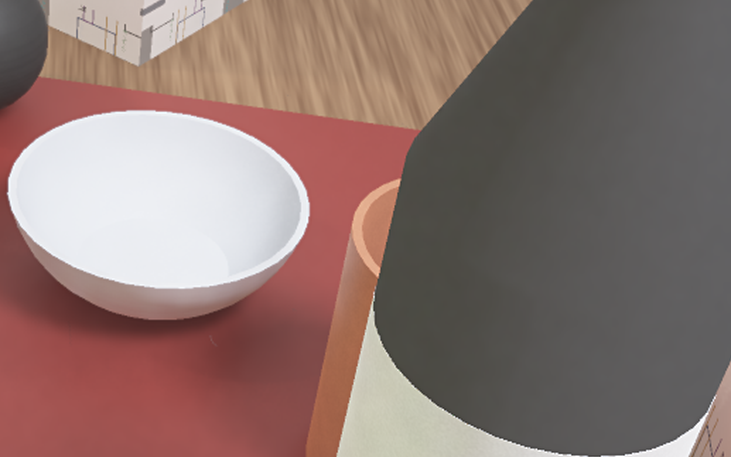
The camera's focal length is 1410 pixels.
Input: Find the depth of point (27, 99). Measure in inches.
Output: 24.5
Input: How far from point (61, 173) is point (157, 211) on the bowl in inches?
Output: 1.7
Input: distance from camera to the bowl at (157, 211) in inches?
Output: 22.1
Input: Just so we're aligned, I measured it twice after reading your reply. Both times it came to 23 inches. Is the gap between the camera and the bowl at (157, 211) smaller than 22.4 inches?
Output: no
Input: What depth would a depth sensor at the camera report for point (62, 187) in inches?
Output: 22.2
